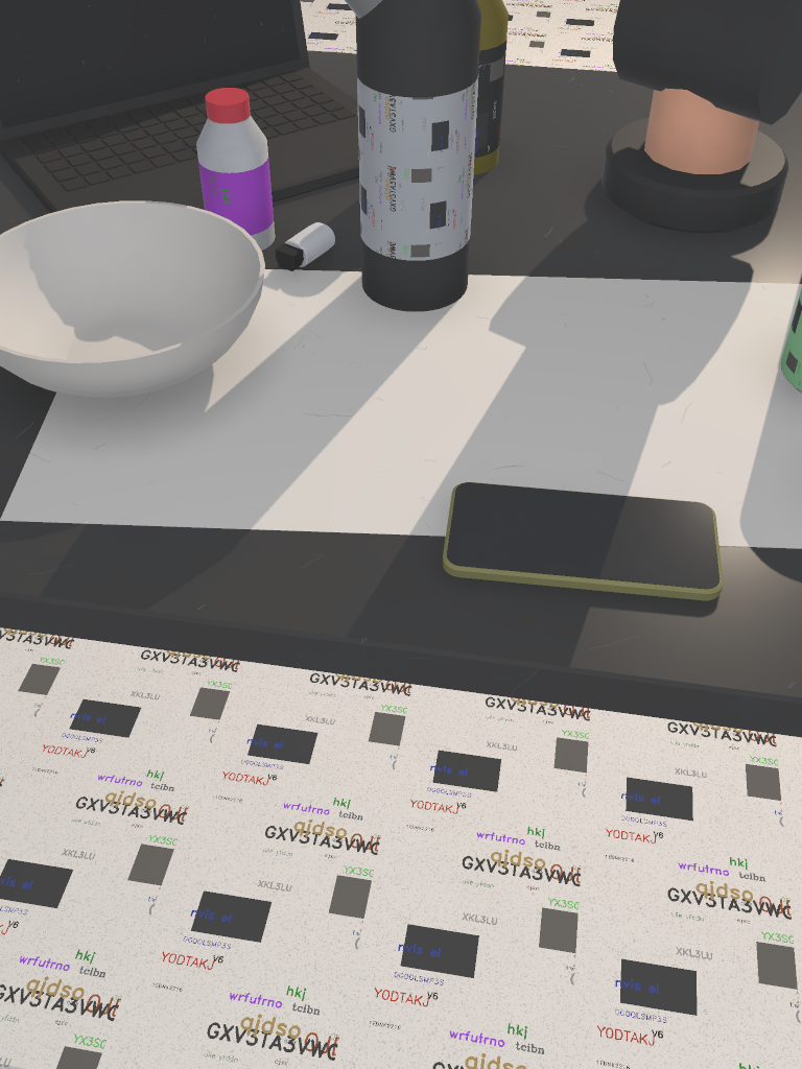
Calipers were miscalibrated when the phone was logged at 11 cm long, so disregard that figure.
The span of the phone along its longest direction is 14.5 cm.
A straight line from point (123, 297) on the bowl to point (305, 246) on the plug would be 13.4 cm long.
